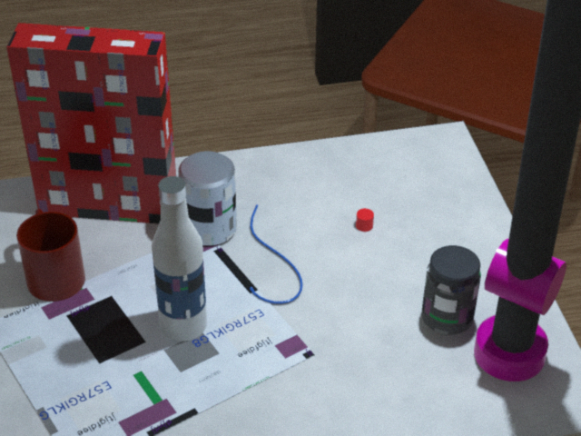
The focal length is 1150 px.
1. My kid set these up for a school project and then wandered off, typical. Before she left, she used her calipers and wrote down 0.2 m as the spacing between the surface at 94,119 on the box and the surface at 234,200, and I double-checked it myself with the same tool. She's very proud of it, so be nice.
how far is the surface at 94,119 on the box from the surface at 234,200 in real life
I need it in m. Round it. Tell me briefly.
I get 0.2 m.
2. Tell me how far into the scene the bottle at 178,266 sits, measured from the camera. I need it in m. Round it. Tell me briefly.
The depth is 1.3 m.
